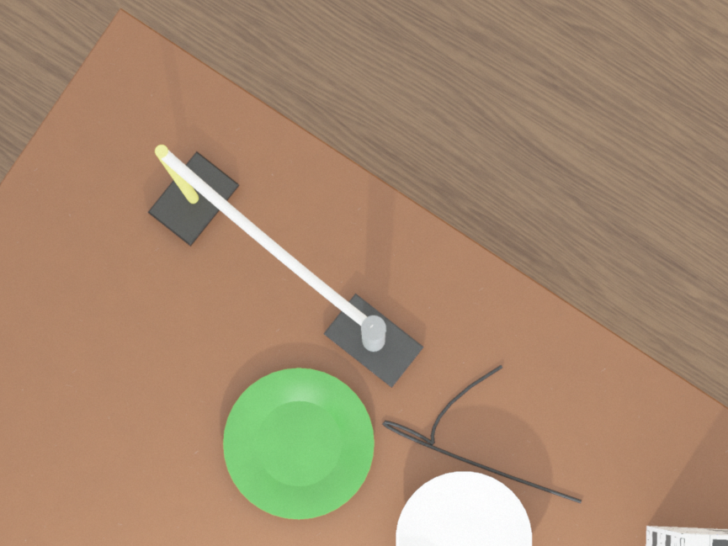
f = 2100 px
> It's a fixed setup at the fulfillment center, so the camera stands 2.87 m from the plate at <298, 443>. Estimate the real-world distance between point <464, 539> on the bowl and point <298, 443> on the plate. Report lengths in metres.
0.26 m
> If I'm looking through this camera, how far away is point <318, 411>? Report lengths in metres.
2.87 m
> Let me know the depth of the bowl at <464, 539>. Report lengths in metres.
2.86 m
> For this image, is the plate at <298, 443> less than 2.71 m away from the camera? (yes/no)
no
